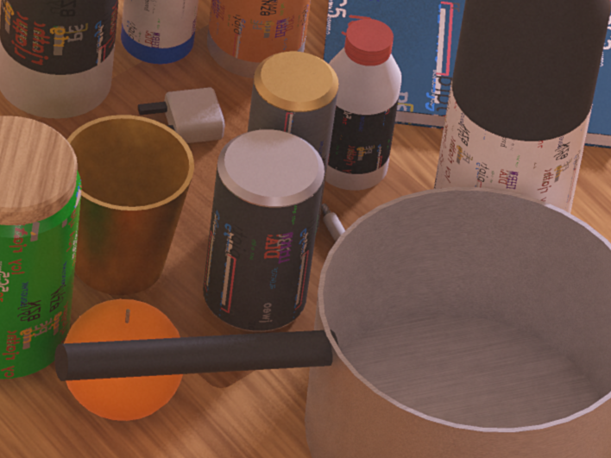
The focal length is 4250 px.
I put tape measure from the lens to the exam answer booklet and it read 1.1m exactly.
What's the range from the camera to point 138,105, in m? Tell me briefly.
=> Depth: 2.79m.
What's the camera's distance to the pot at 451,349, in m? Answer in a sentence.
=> Its depth is about 2.67m.
